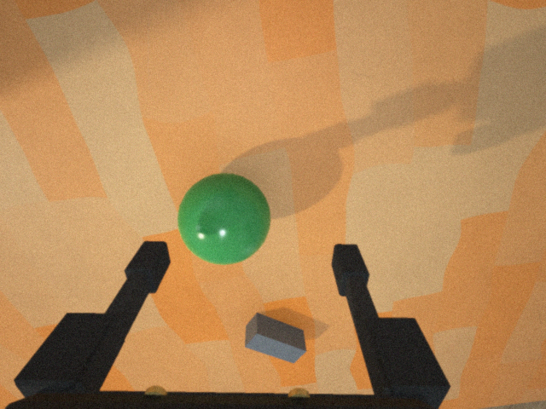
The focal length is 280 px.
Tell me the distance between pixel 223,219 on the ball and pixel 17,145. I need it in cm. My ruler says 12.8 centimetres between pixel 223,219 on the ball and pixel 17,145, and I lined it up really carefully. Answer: 12.8
